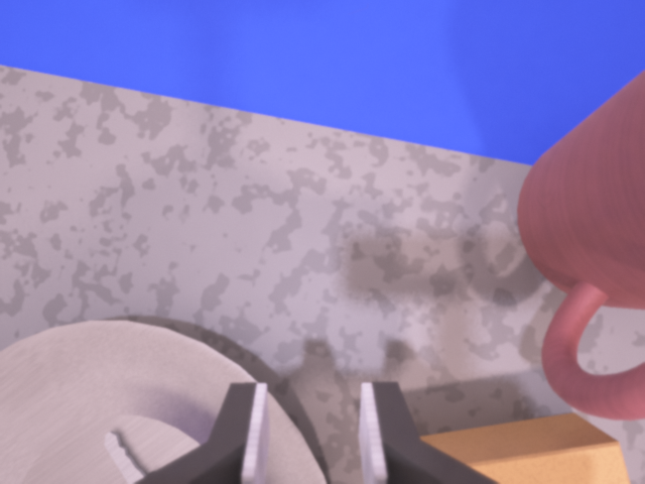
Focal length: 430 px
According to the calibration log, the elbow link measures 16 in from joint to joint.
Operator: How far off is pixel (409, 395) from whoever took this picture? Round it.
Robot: 7 in
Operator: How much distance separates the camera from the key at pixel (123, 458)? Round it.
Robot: 7 in
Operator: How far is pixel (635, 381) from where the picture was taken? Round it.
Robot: 3 in
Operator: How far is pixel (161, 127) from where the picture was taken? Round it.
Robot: 8 in
